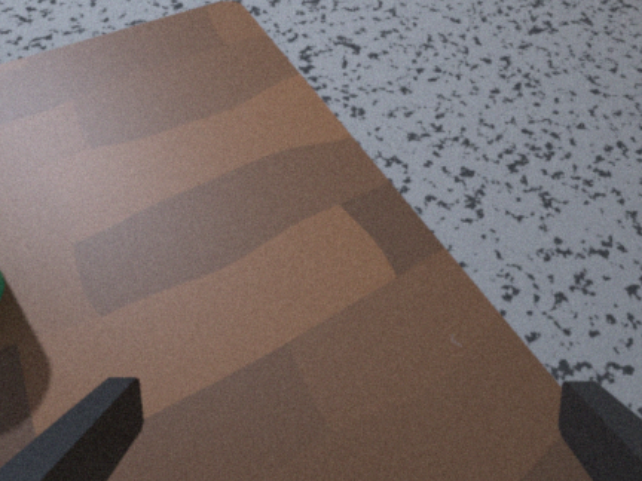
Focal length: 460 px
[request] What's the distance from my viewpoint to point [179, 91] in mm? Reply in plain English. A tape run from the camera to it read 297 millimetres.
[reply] From what you told me, 297 millimetres.
